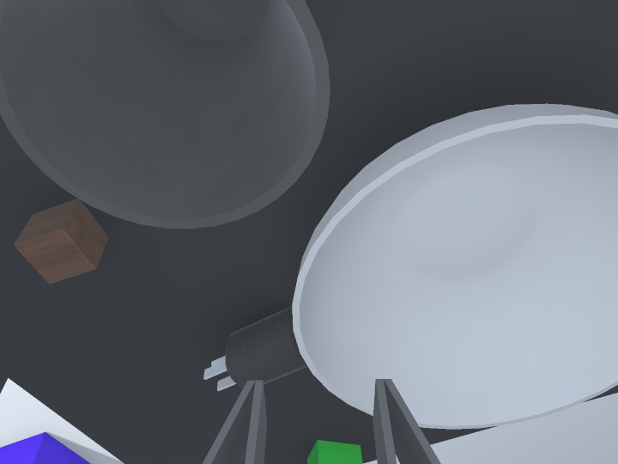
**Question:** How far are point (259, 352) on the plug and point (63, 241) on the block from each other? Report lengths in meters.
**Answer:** approximately 0.113 m

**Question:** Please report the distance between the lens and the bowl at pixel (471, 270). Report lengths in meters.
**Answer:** approximately 0.288 m

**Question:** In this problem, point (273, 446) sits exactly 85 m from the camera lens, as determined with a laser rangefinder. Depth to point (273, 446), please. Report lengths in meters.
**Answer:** That 85 m doesn't fit this picture. I'd estimate 0.394 m.

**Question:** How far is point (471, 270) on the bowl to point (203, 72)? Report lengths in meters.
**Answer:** approximately 0.177 m

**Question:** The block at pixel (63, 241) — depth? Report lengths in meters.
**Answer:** approximately 0.237 m

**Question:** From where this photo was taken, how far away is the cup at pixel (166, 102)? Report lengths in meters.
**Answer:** approximately 0.169 m

